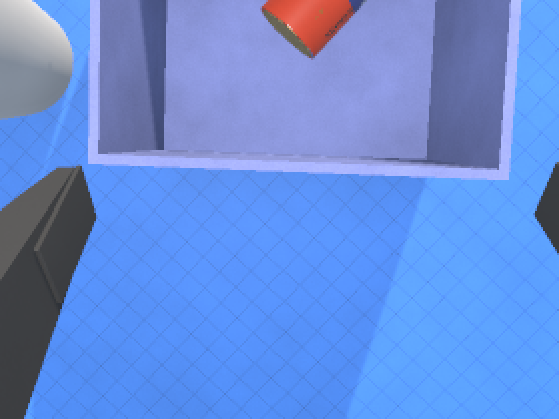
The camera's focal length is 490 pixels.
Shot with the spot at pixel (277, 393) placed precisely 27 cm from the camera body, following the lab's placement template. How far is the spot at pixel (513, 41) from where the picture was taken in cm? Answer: 15.6 cm
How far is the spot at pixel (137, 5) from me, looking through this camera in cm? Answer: 19.4 cm
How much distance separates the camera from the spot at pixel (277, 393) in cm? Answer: 27 cm
